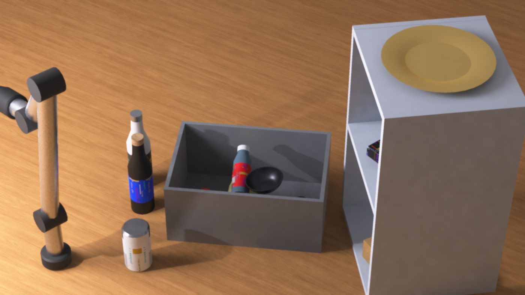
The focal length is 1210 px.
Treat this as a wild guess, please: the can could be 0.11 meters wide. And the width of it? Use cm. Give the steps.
Depth ~ 284.8 cm
Endpoints: (123, 246), (150, 243)
Size in pixels = sqrt((150 - 123)**2 + (246 - 243)**2) = 27 px
True size = depth * size in pixels / focal length = 284.8 * 27 / 1210 = 6.4 cm
